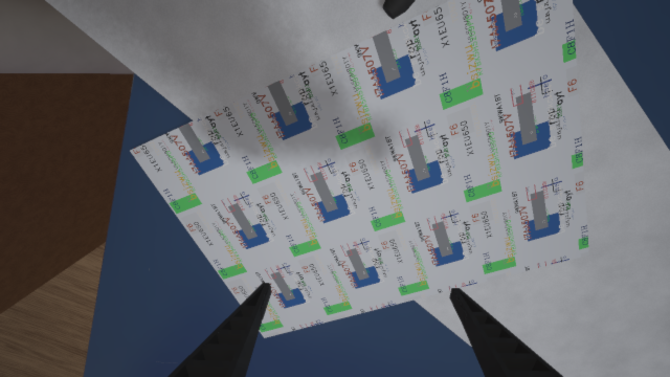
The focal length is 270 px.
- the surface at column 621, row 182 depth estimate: 18.7 cm
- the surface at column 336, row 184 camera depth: 19.8 cm
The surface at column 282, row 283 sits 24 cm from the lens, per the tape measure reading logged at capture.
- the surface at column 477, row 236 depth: 21 cm
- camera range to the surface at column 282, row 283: 24 cm
